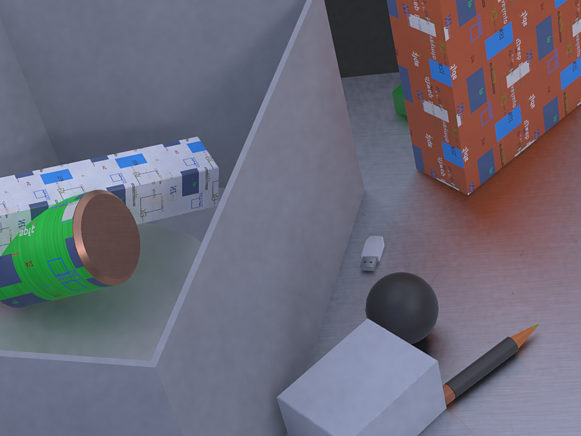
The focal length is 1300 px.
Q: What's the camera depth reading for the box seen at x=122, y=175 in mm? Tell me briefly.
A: The depth is 1022 millimetres.
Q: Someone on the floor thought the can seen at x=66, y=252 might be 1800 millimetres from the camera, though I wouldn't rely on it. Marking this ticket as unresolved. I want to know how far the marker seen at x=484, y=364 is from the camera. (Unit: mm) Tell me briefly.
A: About 975 millimetres from the camera.
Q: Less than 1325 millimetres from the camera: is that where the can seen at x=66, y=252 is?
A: yes
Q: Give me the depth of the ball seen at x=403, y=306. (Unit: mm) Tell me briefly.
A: 983 millimetres or so.
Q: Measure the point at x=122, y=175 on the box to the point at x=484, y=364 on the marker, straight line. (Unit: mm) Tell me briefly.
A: I'd say 316 millimetres.
